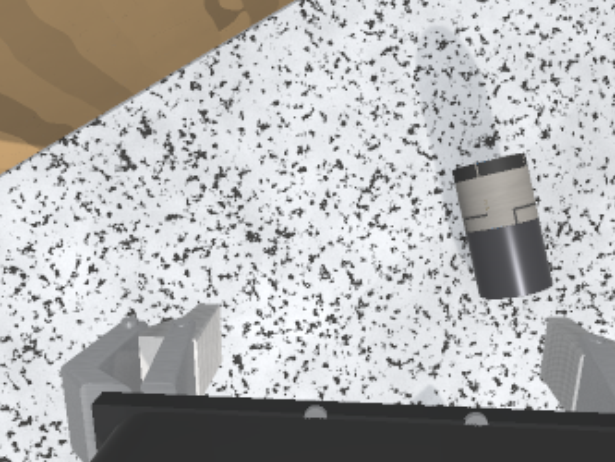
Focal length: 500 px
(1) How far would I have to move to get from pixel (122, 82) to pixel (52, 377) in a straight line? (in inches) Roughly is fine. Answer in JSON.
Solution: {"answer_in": 20}
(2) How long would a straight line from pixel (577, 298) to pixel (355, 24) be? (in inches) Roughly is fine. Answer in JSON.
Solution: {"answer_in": 7}
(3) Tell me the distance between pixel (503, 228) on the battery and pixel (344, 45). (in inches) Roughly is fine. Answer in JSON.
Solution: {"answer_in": 4}
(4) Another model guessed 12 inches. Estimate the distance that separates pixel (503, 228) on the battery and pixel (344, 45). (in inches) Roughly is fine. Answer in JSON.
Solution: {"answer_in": 4}
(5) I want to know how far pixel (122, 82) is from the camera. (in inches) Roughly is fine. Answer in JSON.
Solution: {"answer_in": 26}
